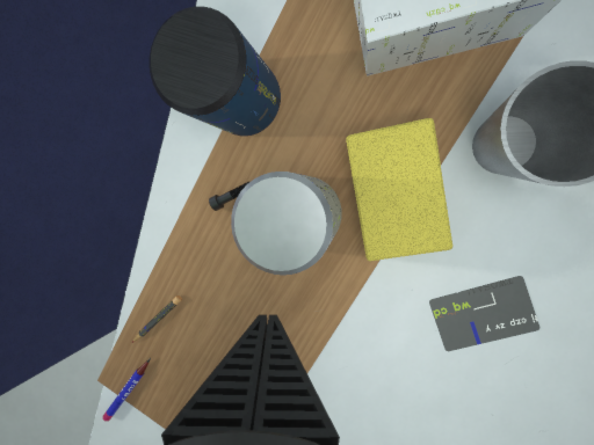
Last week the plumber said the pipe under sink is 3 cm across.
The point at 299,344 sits 36 cm from the camera.
